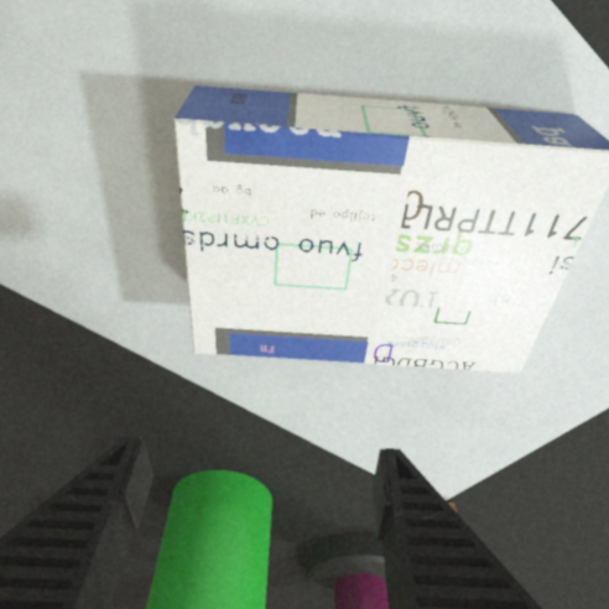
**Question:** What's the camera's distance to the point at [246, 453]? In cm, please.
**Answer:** 34.7 cm

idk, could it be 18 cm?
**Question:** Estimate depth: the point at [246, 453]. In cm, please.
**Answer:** 34.7 cm

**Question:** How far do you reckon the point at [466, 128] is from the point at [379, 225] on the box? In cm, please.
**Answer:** 4.5 cm

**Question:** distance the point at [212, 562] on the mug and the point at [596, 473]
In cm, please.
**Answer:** 26.5 cm

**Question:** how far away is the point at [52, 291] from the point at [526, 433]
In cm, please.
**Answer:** 29.2 cm

